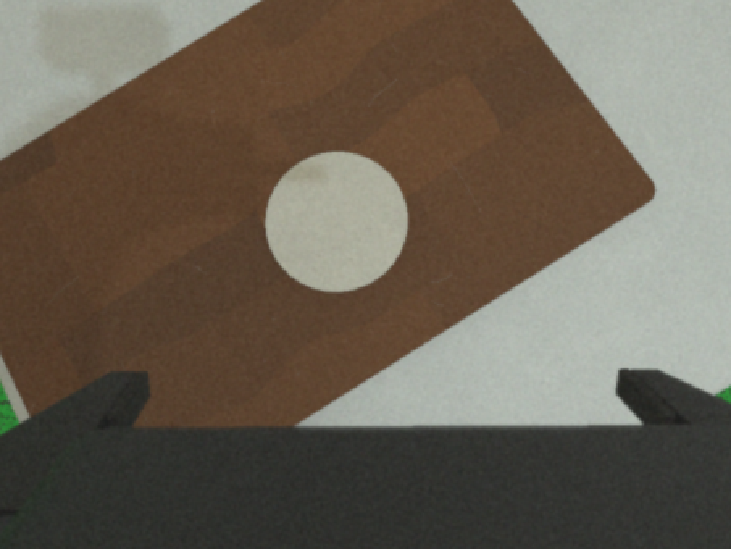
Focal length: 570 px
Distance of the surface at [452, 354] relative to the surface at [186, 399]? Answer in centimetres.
about 17.6 centimetres

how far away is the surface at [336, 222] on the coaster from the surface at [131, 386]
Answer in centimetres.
about 26.9 centimetres

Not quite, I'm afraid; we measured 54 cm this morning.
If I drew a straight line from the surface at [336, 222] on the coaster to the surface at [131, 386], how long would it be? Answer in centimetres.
54 centimetres

